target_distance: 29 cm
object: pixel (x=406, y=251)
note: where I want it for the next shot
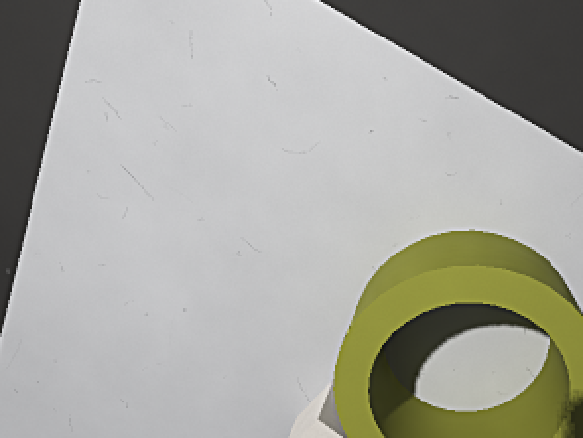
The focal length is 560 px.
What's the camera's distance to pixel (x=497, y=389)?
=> 24 cm
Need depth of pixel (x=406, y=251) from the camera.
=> 22.7 cm
